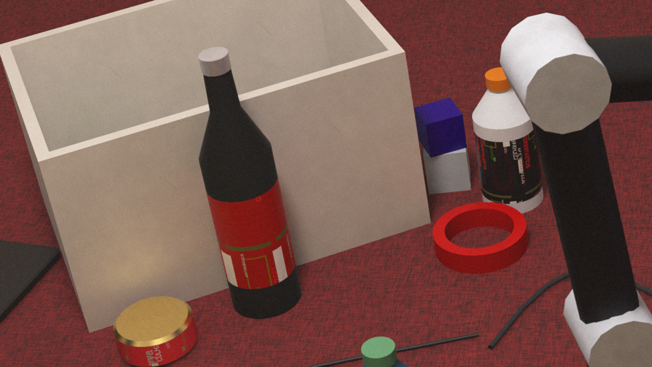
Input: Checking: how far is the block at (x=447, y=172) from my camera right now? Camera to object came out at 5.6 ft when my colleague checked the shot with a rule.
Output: 5.6 ft.
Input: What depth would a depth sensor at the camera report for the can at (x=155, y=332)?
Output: 5 ft.
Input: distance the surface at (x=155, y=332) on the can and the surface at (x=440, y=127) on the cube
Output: 1.2 ft.
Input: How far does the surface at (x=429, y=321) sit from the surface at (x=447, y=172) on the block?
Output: 0.7 ft.
